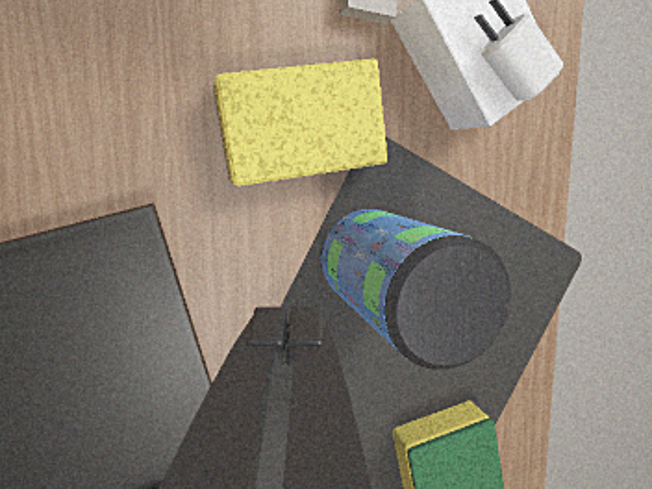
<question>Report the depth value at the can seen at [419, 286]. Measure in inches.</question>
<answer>Roughly 8.8 in.</answer>
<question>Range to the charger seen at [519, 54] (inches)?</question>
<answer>Roughly 10.8 in.</answer>
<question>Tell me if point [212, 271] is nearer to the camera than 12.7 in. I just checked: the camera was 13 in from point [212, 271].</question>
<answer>No.</answer>
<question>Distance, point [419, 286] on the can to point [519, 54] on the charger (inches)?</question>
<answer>Roughly 6.1 in.</answer>
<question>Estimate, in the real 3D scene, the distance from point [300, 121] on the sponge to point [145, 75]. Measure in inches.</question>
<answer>Roughly 3.9 in.</answer>
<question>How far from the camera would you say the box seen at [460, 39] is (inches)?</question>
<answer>Roughly 11.6 in.</answer>
